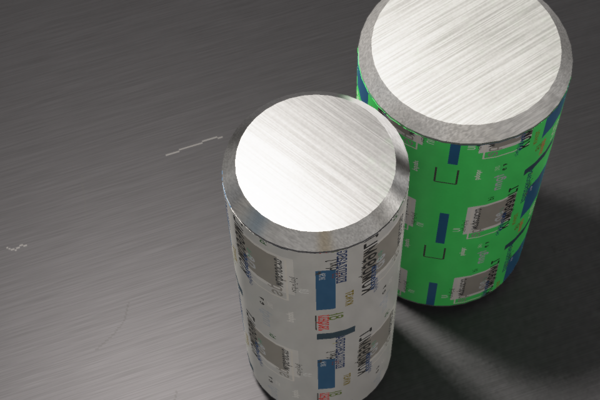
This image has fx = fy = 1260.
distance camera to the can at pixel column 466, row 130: 37.1 centimetres
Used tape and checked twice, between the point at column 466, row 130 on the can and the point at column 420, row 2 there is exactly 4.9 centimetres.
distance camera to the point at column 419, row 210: 41.5 centimetres
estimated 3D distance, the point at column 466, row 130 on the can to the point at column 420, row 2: 4.9 centimetres
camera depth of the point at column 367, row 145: 35.6 centimetres
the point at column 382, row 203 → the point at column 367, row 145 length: 1.9 centimetres
